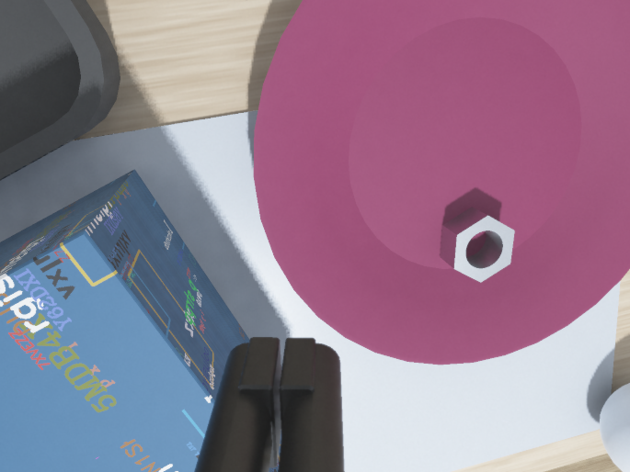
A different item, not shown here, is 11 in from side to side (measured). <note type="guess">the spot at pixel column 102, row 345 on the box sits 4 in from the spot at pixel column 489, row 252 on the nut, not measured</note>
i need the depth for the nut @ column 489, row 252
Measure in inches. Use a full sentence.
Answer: The distance from the camera to the nut @ column 489, row 252 is 10 in.
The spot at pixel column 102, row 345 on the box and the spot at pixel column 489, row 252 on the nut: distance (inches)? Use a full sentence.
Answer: A string stretched from the spot at pixel column 102, row 345 on the box to the spot at pixel column 489, row 252 on the nut would measure 8 in.
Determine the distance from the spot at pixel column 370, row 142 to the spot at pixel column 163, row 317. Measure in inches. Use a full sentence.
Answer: The 3D distance between the spot at pixel column 370, row 142 and the spot at pixel column 163, row 317 comes to 5 in.
